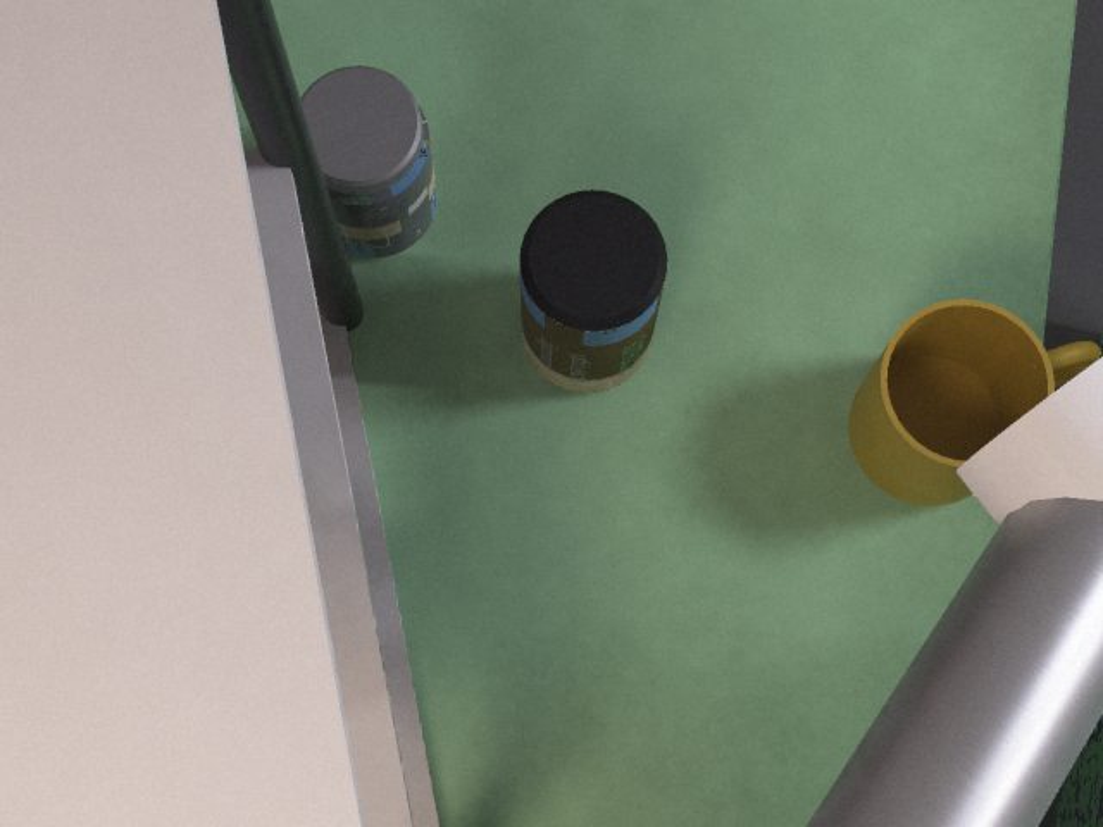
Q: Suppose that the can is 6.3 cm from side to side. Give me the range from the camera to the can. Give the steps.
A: True span ≈ 6.3 cm (from the question)
Opposite edges: (521, 291), (662, 291)
Apparent span = 662 − 521 = 141 px
Focal length ≈ 1950 px
Depth = focal length × true span / apparent span = 1950 × 6.3 / 141 = 87.1 cm
